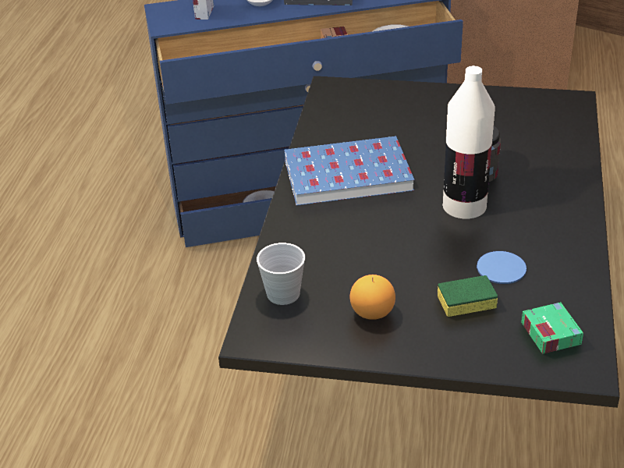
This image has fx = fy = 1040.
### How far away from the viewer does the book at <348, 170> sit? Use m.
2.16 meters.

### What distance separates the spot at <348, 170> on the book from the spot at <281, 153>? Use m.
1.18 meters.

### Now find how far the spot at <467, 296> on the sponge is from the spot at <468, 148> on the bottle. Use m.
0.3 meters.

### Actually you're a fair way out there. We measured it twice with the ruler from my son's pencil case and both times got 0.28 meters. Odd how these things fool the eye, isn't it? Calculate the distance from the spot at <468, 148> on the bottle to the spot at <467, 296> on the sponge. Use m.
0.28 meters.

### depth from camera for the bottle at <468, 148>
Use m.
1.84 meters.

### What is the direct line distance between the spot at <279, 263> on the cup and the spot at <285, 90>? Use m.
1.29 meters.

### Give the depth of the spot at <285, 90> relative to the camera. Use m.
2.99 meters.

